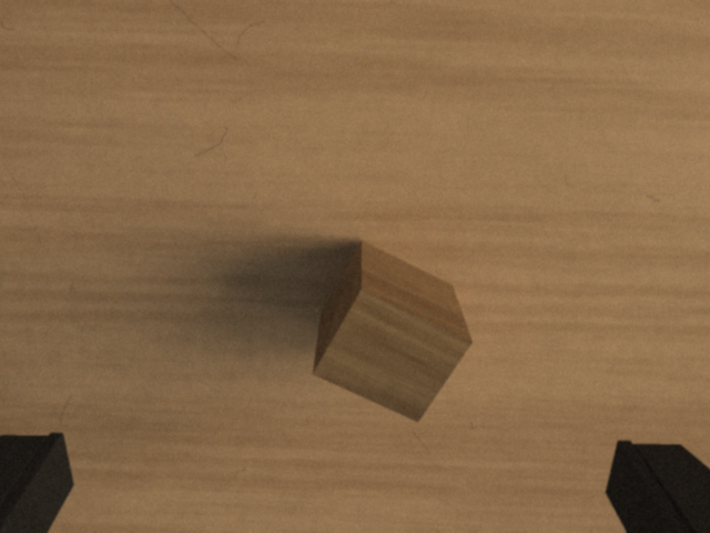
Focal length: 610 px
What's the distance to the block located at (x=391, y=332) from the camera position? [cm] Roughly 11.1 centimeters from the viewpoint.
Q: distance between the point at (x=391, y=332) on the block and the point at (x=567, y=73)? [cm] ~6 centimeters
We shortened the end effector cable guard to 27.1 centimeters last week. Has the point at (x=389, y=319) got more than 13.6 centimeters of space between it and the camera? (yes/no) no
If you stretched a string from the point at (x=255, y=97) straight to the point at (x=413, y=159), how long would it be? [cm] About 3.4 centimeters, straight-line.
